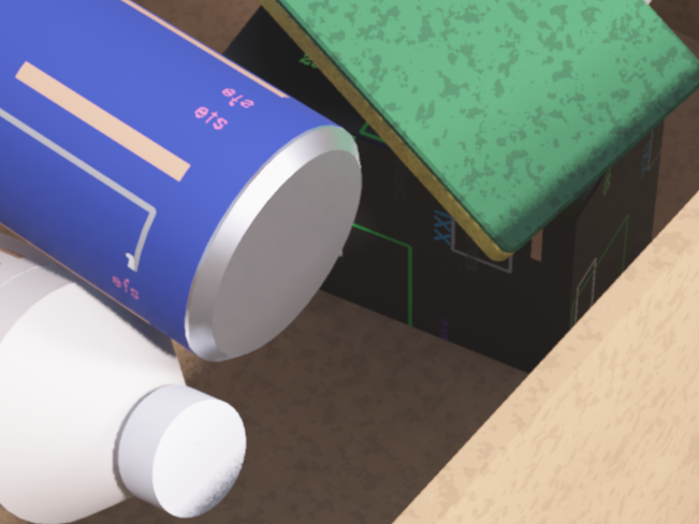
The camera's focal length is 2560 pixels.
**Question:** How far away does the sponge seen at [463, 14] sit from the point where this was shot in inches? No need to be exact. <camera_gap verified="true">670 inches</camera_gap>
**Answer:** I think there's been a mix-up: it looks like 26 inches, not 670 inches.

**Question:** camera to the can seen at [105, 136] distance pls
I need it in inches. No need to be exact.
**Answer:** Approx. 24 inches.

